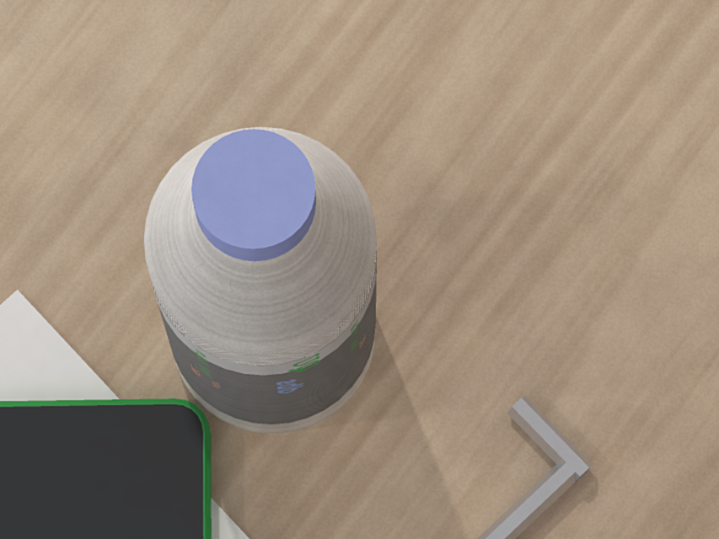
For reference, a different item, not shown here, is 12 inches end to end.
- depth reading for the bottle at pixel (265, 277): 30.3 inches
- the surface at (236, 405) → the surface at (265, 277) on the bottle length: 4.2 inches
